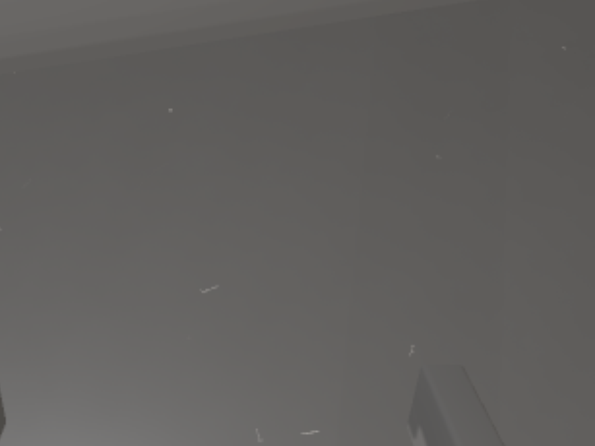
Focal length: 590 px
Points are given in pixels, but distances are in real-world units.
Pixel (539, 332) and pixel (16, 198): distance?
About 43 cm
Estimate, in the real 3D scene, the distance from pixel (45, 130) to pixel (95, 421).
About 26.7 cm
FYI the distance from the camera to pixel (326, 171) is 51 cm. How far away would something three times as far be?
153 cm
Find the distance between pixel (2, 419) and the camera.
About 13.1 cm
